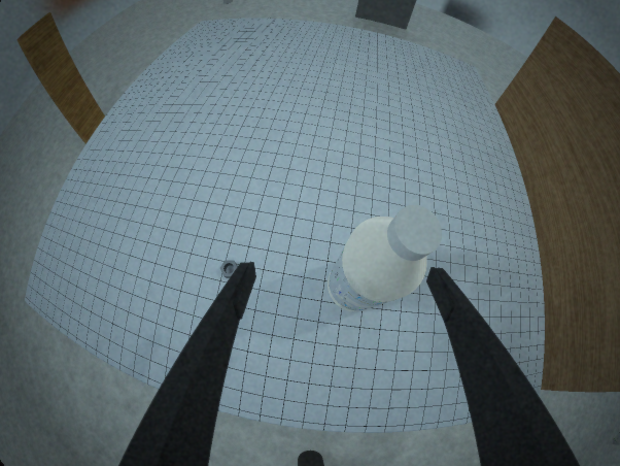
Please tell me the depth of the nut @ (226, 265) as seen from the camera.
Roughly 282 millimetres
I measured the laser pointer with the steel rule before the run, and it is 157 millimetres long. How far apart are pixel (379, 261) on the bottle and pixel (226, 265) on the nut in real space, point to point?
Roughly 194 millimetres
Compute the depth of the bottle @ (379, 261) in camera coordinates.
Roughly 151 millimetres
